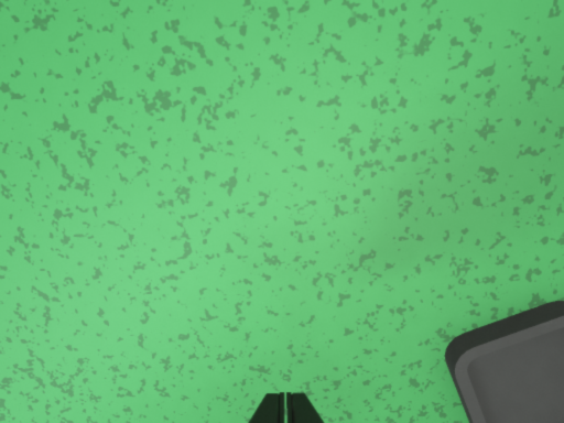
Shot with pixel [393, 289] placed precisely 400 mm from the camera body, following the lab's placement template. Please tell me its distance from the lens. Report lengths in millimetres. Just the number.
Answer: 400
